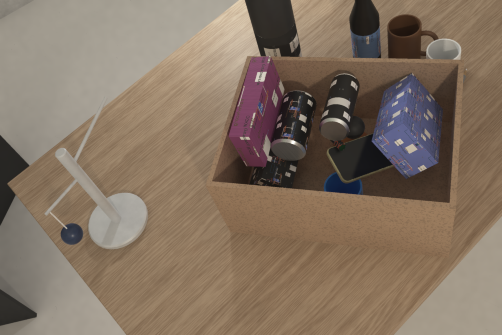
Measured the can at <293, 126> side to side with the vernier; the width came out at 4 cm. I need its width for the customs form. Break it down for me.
True size ≈ 4.0 cm (your figure)
No estimate is needed, so the answer is 4.0 cm.
